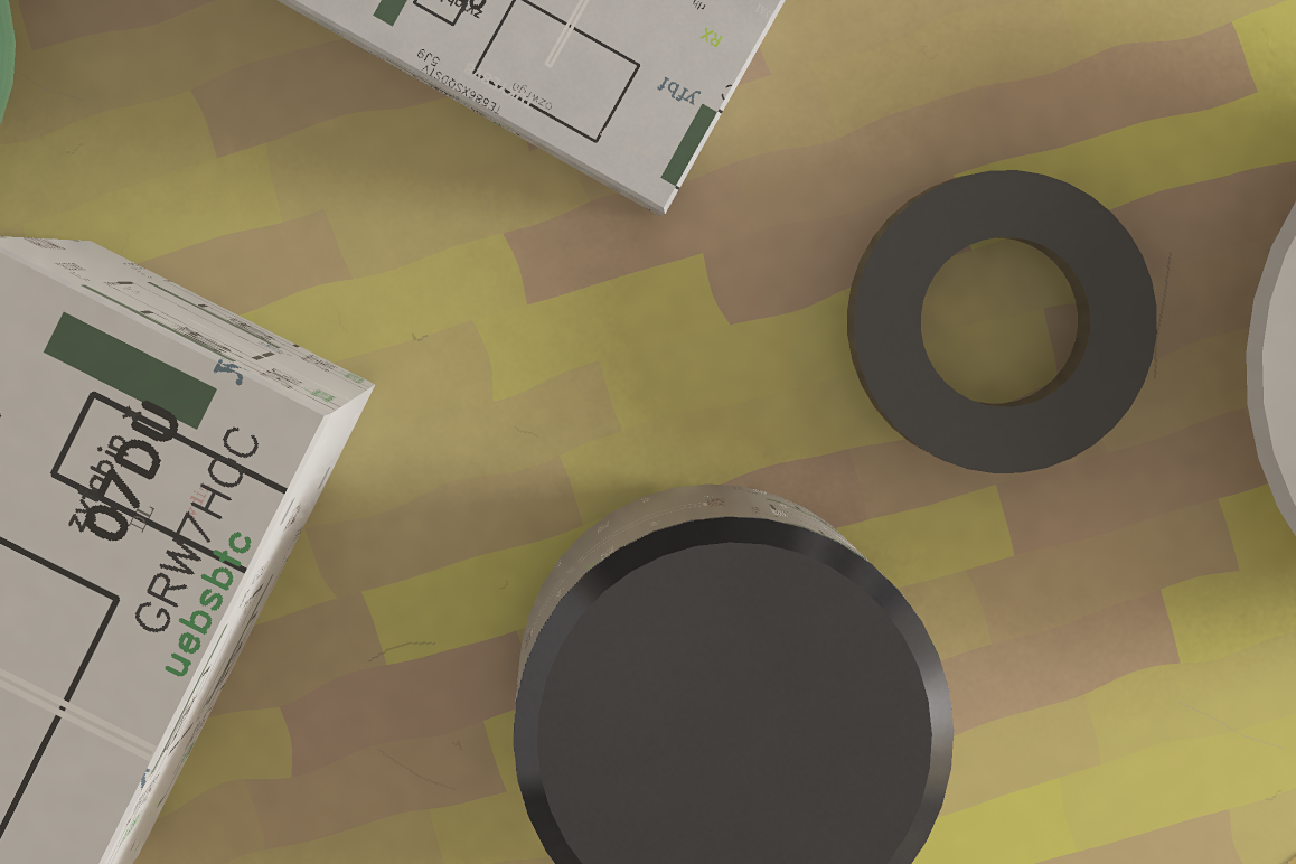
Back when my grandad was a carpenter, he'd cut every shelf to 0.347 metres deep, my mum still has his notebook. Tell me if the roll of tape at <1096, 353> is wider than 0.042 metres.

yes

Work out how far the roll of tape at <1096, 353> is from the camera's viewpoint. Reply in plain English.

That's 0.775 metres.

